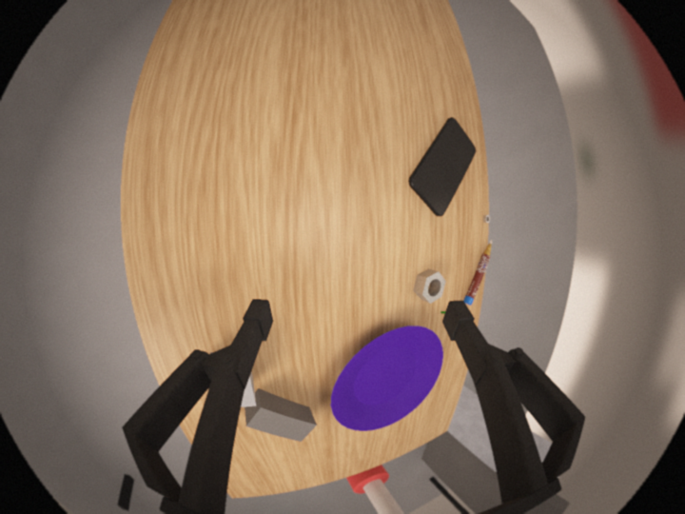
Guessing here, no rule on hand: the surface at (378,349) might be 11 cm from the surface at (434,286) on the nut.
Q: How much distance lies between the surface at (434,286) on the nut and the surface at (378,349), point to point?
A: 11.6 cm.
